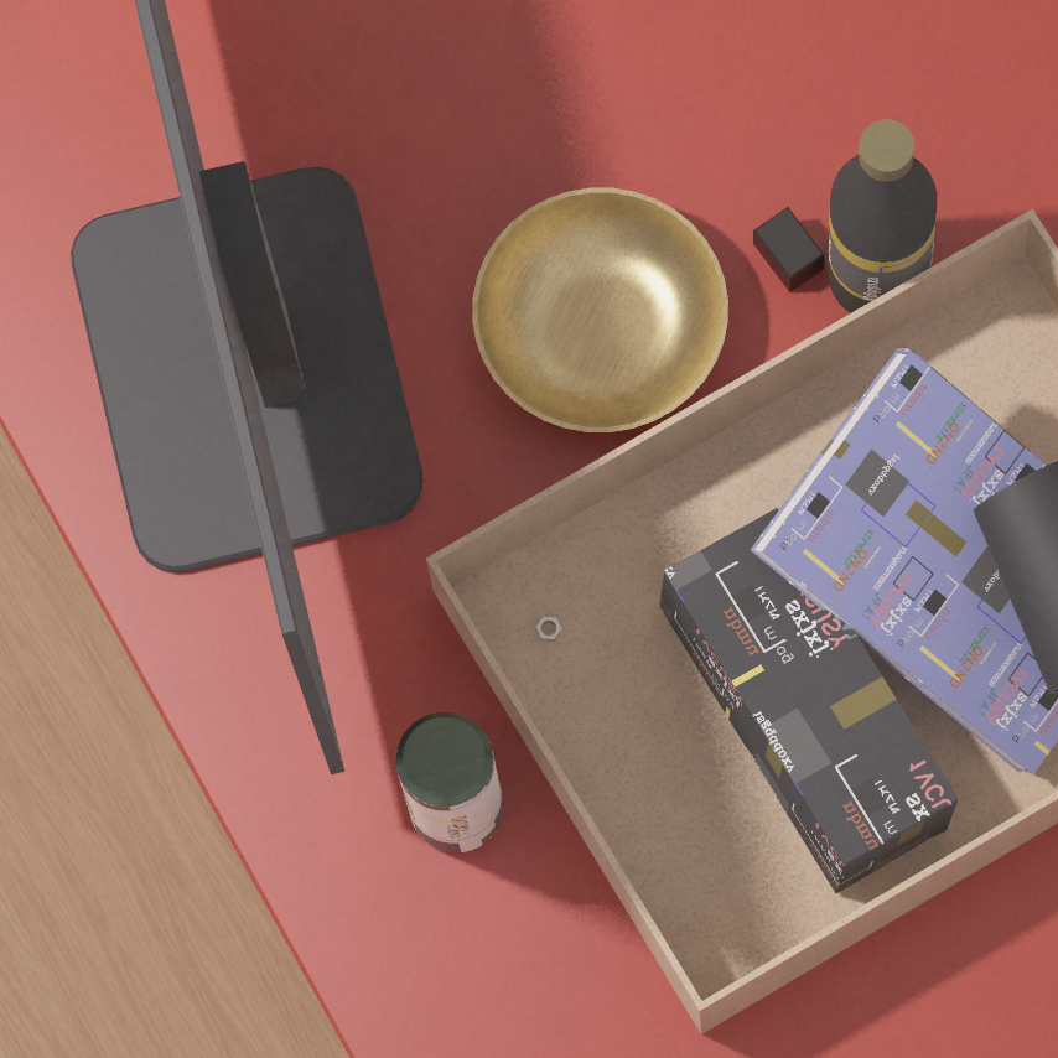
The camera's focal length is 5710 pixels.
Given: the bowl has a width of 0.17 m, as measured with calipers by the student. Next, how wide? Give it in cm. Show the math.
Actual span = 17.0 cm (given)
There's nothing to calculate: the width is 17.0 cm.
